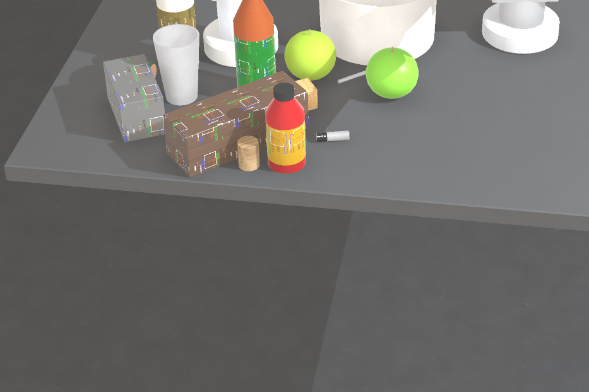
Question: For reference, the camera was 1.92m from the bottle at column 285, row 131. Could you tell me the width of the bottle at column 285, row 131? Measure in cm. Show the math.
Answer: Distance from the camera = 192.0 cm (your figure)
Edges: (265, 128), (304, 127)
Span in the image = sqrt((304 - 265)**2 + (128 - 127)**2) = 39 px
Focal length ~ 1330 px
Actual span = distance from the camera * span in the image / focal length = 192.0 * 39 / 1330 = 5.6 cm
